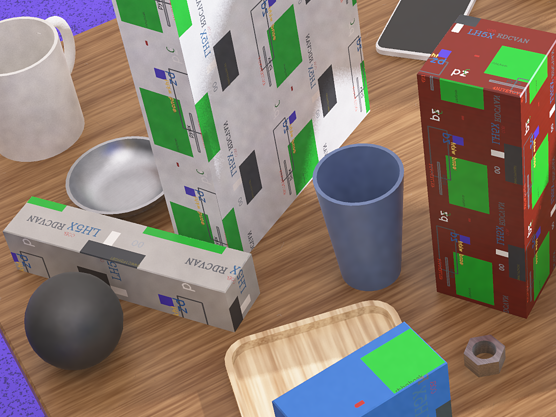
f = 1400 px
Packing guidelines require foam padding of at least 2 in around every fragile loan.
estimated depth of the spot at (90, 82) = 51.1 in.
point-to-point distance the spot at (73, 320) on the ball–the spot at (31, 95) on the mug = 10.4 in.
